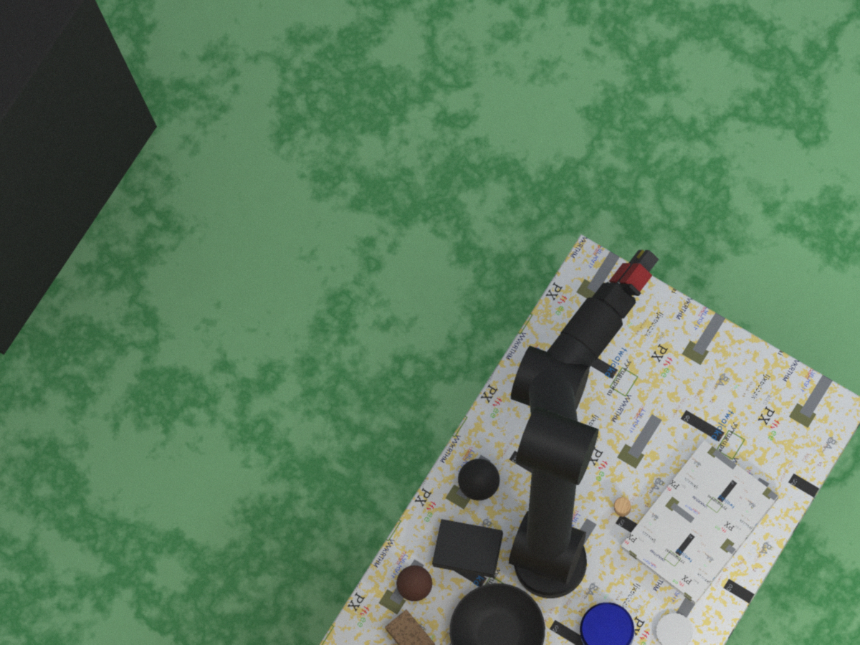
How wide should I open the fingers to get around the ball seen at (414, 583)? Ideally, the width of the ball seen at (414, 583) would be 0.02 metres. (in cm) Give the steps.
Depth ≈ 527.6 cm
Opposite edges: (396, 583), (431, 583)
Size in pixels = 431 - 396 = 35 px
Focal length ≈ 3370 px
True size = depth × size in pixels / focal length = 527.6 × 35 / 3370 = 5.5 cm
